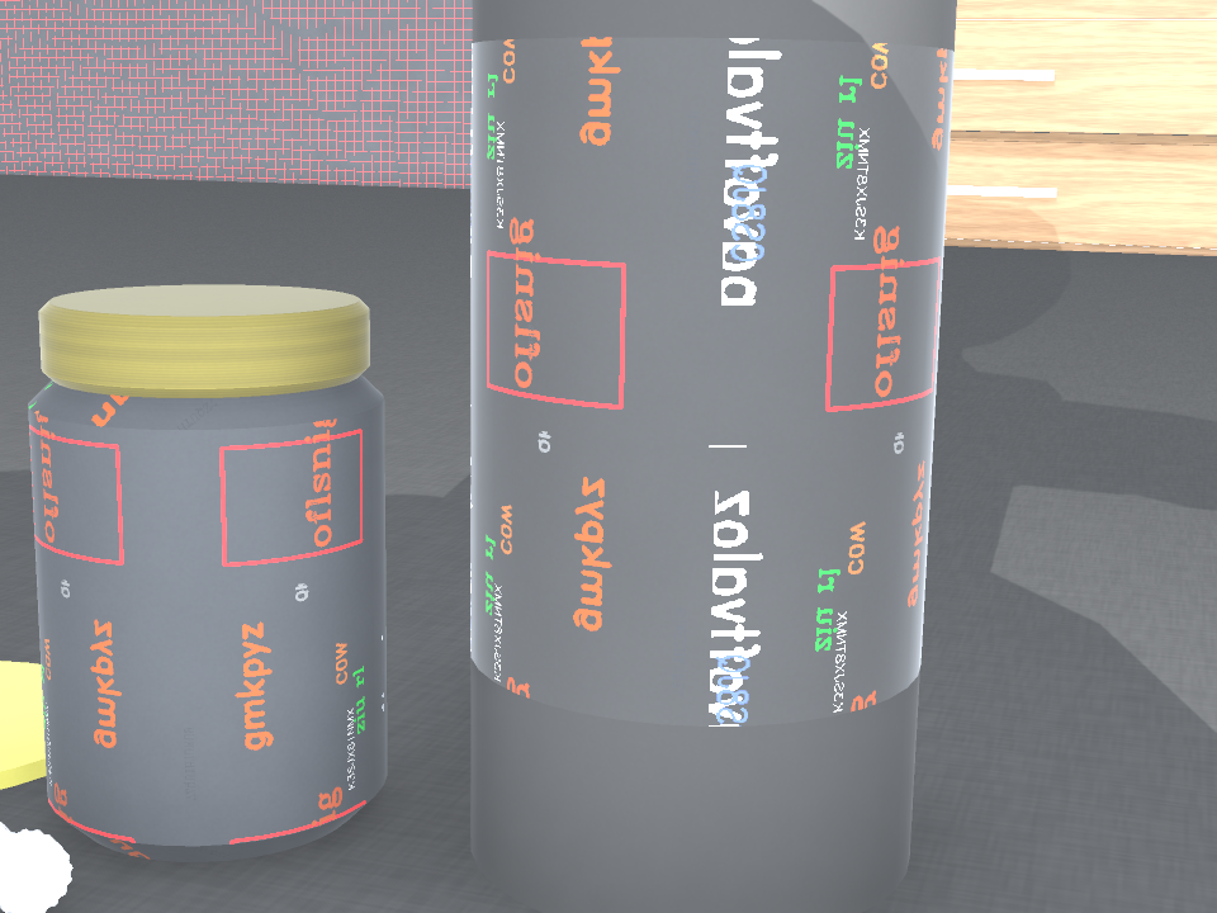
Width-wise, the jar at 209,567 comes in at 66 mm.
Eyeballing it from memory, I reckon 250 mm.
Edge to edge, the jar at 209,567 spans 66 mm.
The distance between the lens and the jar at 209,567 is 311 mm.
